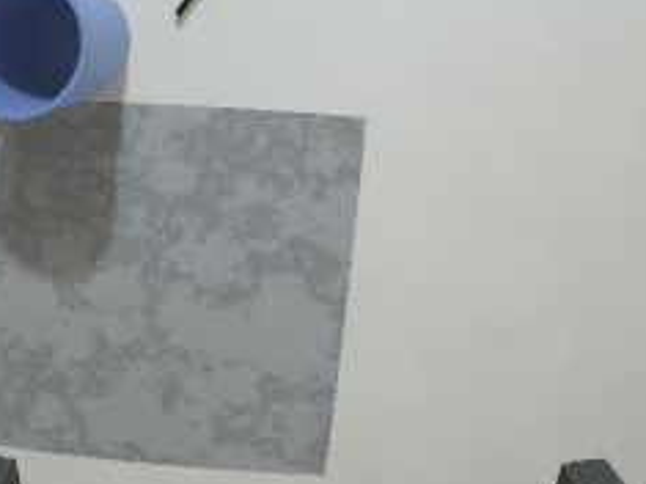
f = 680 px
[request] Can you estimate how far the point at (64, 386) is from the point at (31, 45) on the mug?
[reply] ~228 mm
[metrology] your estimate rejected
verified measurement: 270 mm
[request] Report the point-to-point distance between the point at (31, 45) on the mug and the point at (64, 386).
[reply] It comes to 270 mm.
